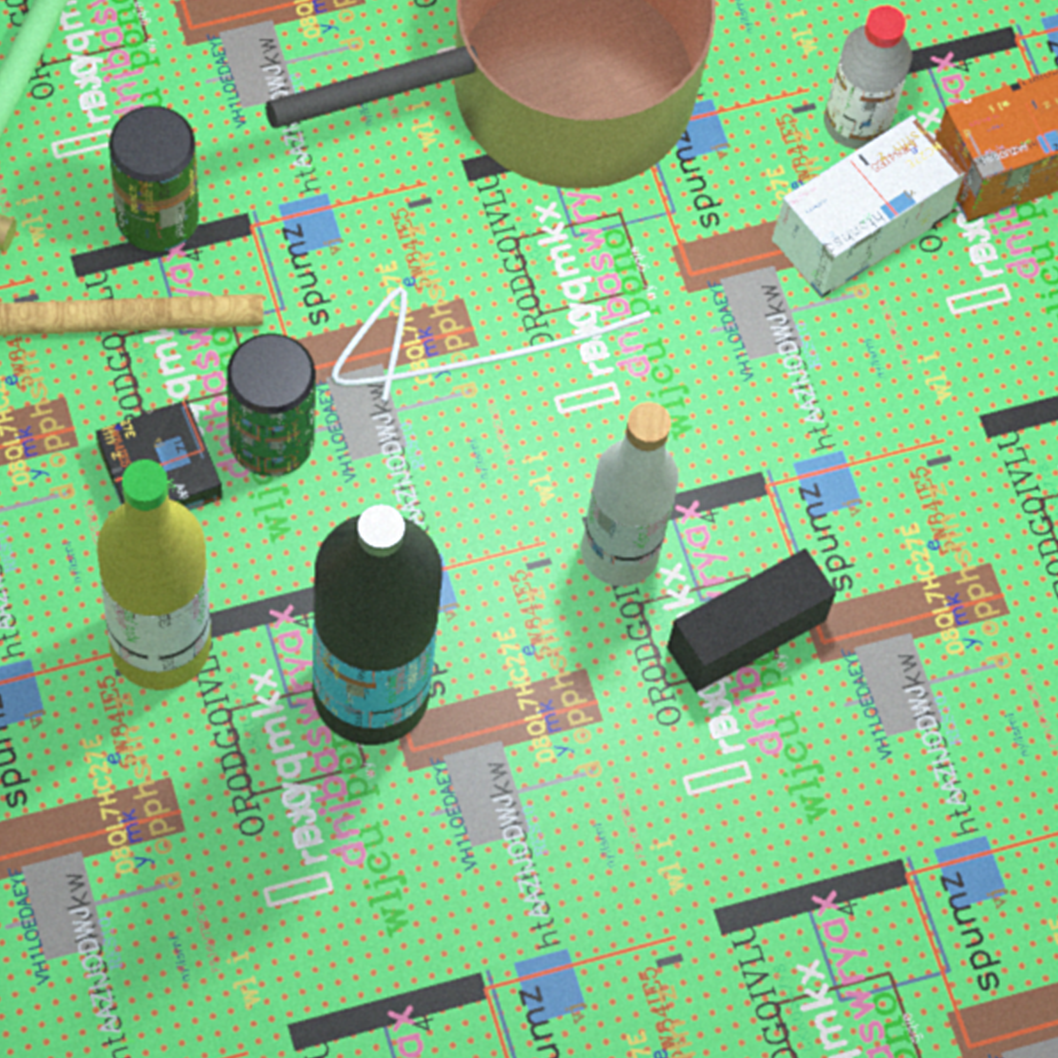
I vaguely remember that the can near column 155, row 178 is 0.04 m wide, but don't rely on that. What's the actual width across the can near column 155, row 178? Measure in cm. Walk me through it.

Distance from the camera ≈ 264.6 cm
Edges: (111, 182), (196, 174)
Size in pixels = √((196 - 111)² + (182 - 174)²) = 85 px
Focal length ≈ 3500 px
True size = distance from the camera × size in pixels / focal length = 264.6 × 85 / 3500 = 6.4 cm
